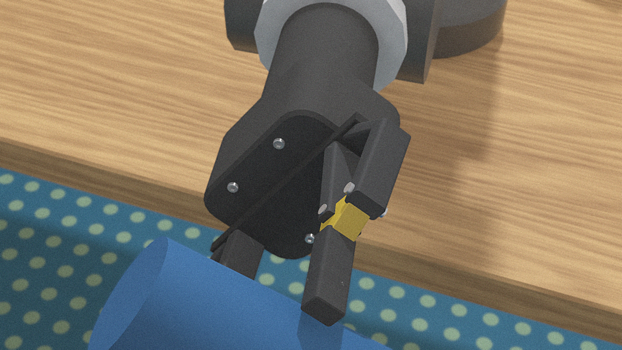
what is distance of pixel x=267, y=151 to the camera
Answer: Roughly 410 mm.
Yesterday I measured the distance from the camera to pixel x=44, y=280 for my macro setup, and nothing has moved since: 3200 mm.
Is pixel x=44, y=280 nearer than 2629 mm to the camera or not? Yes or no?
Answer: No.
